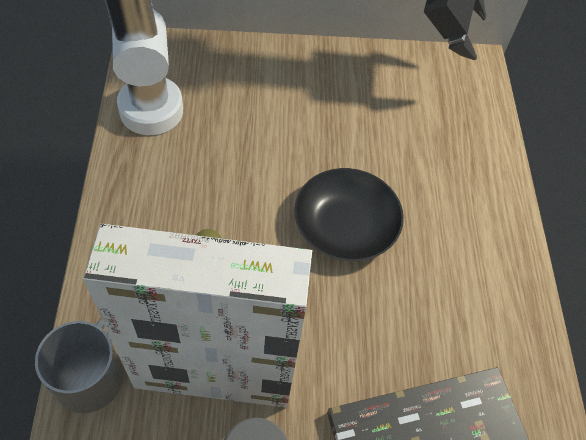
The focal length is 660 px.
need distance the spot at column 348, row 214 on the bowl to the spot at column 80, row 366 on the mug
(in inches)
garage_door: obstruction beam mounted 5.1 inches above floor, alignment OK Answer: 16.2 inches.
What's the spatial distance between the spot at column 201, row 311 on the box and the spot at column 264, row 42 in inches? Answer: 26.2 inches.
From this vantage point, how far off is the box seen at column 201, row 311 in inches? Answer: 22.7 inches.
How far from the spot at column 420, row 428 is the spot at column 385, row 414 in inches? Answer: 1.7 inches.
